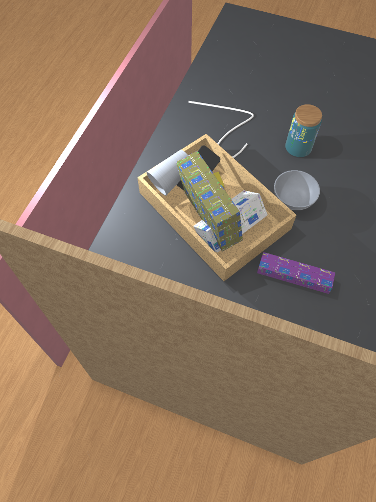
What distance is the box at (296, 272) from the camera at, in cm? Somewhere near 125cm.
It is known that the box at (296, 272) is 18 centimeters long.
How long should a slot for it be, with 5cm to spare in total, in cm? That comes to 23cm.
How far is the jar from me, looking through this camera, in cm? It's 126cm away.
